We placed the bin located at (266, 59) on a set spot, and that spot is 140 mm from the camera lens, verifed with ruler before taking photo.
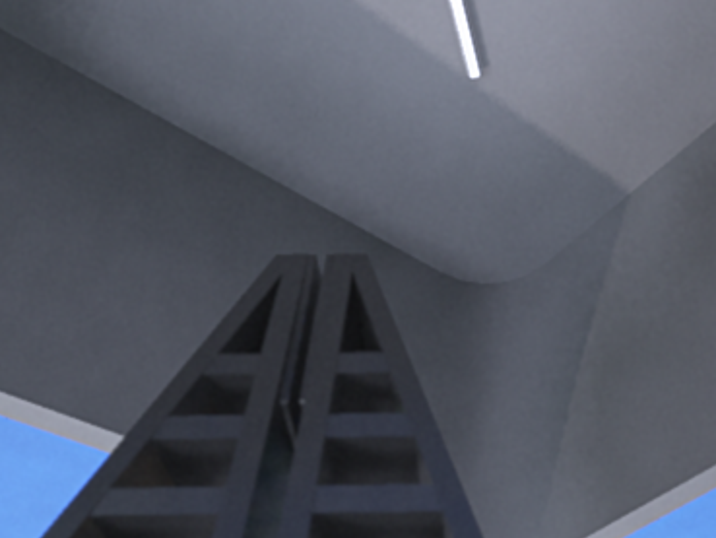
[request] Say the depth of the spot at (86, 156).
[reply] around 135 mm
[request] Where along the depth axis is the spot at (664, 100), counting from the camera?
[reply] around 137 mm
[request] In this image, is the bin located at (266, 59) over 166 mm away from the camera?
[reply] no
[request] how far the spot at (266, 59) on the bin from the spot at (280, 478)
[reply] around 98 mm
